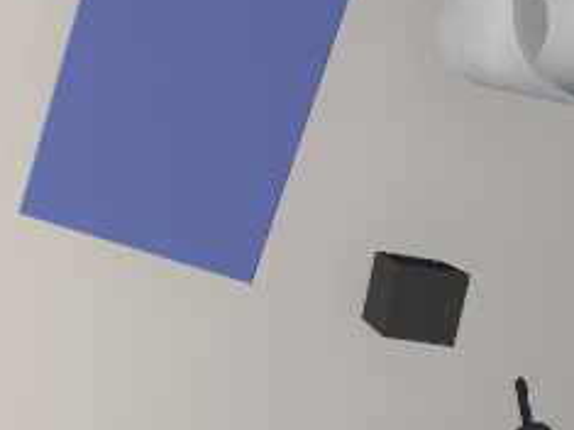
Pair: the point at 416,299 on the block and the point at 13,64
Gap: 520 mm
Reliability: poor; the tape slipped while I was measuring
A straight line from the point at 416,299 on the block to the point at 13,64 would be 241 mm long.
